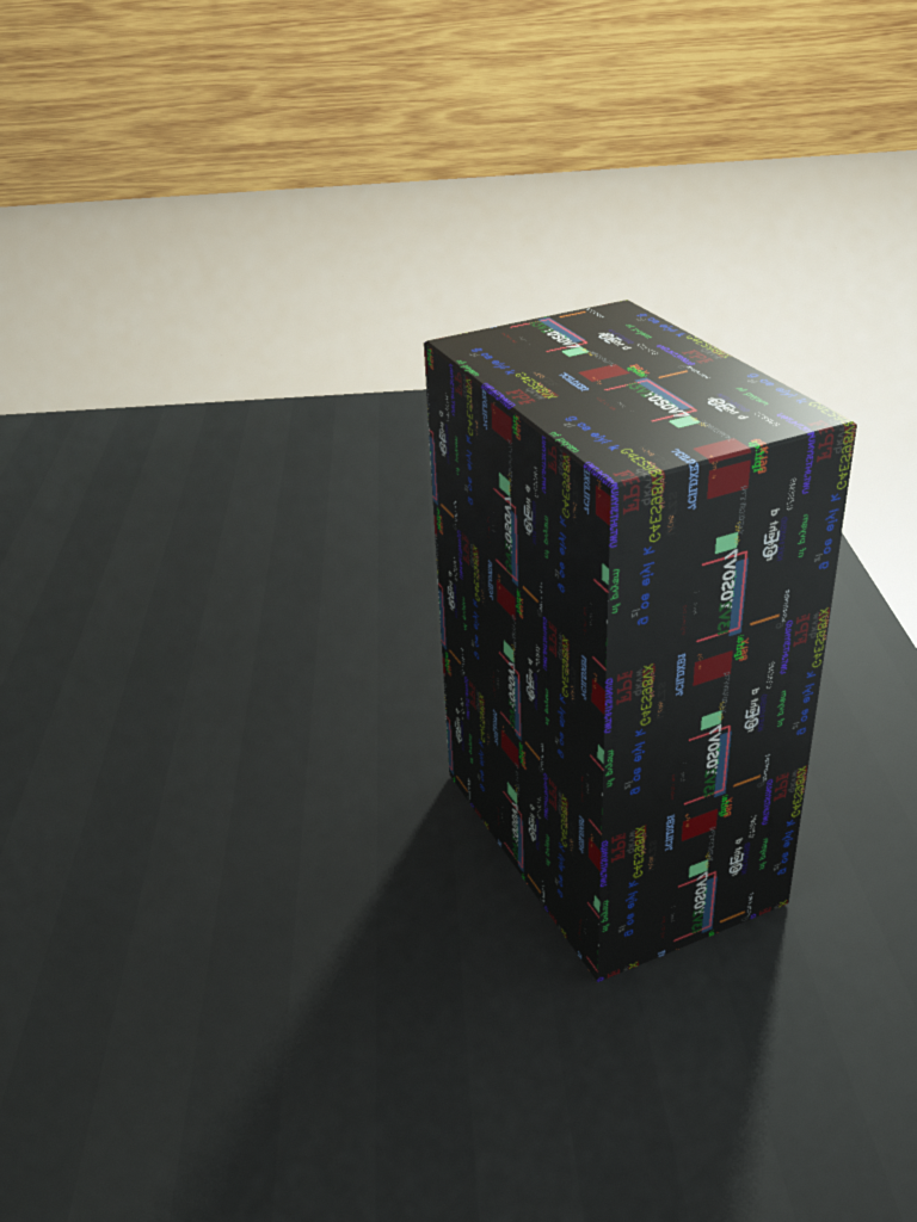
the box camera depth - 29.1 cm
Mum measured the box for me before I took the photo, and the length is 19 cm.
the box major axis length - 19 cm
